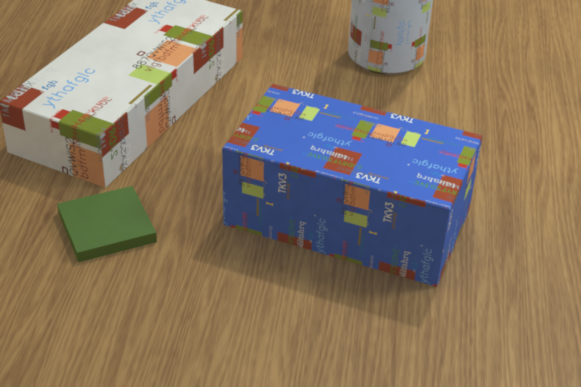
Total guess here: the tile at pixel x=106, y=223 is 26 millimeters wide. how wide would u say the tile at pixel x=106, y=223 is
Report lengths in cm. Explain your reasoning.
Depth ~ 71.7 cm
Opposite edges: (66, 233), (146, 212)
Size in pixels = sqrt((146 - 66)**2 + (233 - 212)**2) = 83 px
Focal length ~ 1030 px
Real size = depth * size in pixels / focal length = 71.7 * 83 / 1030 = 5.8 cm
